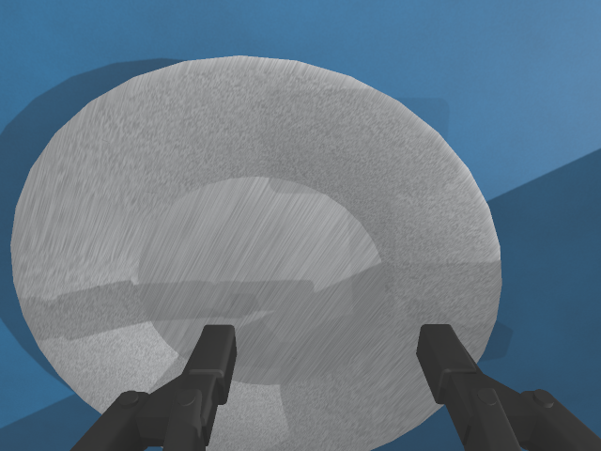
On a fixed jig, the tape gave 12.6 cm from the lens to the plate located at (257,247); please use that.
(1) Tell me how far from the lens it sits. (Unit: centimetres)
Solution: 12.6
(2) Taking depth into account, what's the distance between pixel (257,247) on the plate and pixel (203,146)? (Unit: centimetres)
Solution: 4
